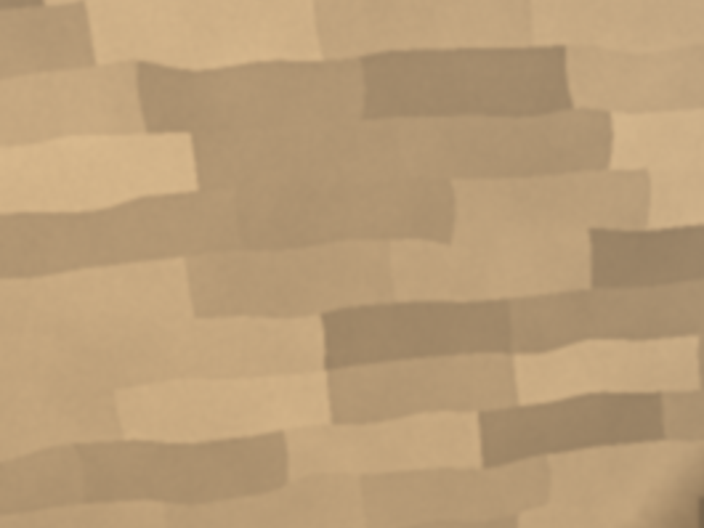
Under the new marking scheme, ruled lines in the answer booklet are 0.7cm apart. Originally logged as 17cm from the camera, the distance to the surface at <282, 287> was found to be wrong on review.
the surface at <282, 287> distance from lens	20.2cm.
